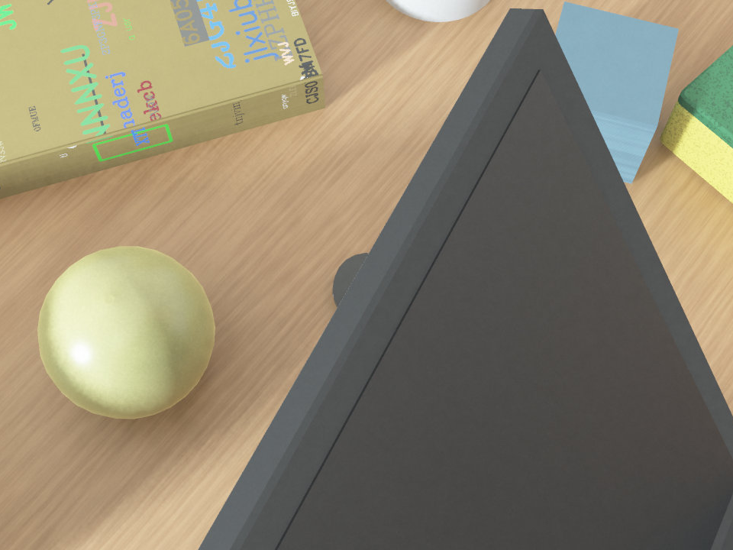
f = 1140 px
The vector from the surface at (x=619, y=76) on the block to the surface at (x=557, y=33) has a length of 2.7 centimeters.
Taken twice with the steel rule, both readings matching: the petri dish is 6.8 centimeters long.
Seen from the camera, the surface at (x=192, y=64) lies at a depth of 42.5 centimeters.
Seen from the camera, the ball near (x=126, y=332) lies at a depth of 34.8 centimeters.
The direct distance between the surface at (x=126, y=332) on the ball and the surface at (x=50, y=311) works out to 2.8 centimeters.
